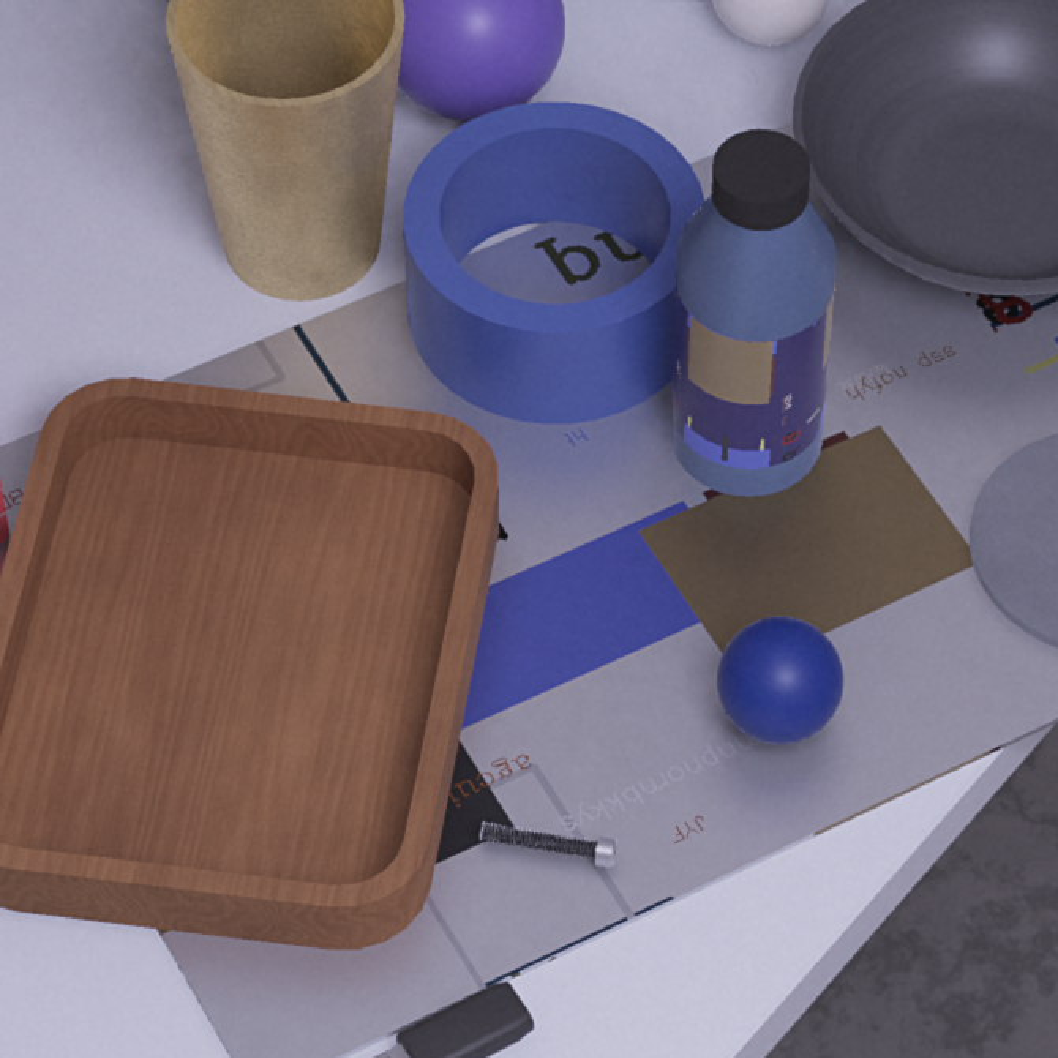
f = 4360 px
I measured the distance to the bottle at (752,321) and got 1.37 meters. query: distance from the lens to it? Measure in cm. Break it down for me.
Depth = 137.0 cm, as given
So the depth is 137.0 cm.
